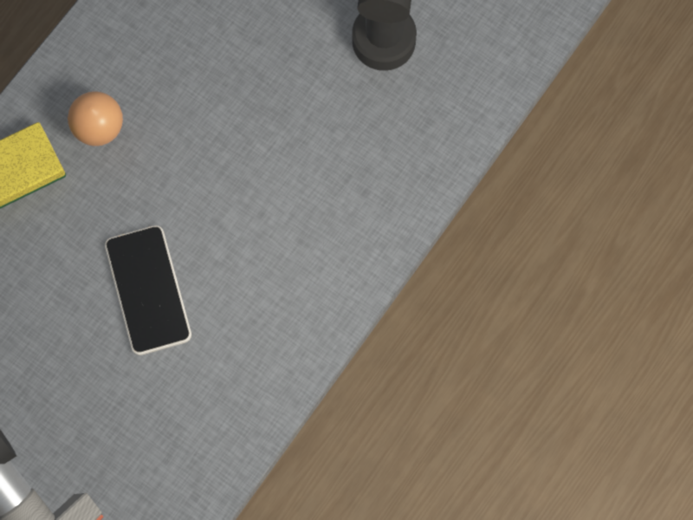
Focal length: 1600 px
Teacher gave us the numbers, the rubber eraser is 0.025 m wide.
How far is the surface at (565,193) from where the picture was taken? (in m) The surface at (565,193) is at a depth of 2.9 m.
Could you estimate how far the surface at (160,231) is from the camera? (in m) The surface at (160,231) is at a depth of 1.9 m.
